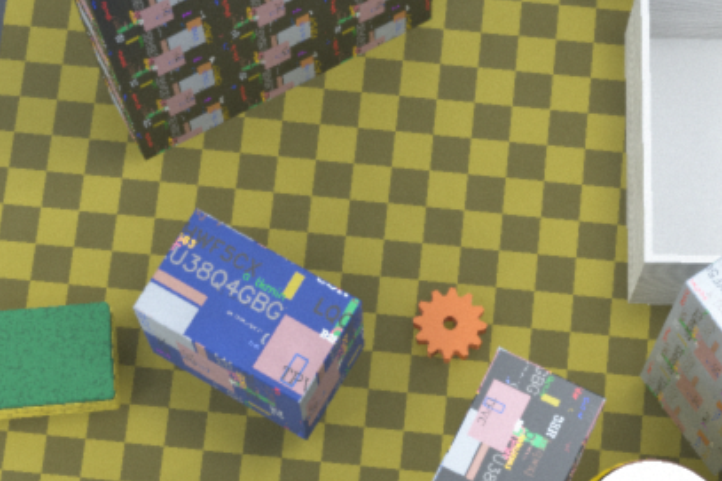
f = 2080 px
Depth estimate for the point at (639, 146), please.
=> 117.3 cm
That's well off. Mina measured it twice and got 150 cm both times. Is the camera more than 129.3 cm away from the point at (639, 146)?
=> yep
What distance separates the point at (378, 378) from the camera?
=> 153.8 cm
